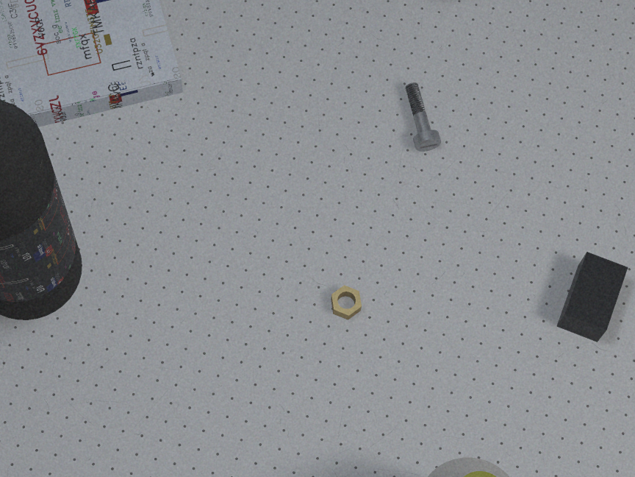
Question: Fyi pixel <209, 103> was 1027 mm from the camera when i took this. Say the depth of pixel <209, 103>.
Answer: 1027 mm

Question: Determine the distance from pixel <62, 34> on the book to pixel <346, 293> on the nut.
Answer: 280 mm

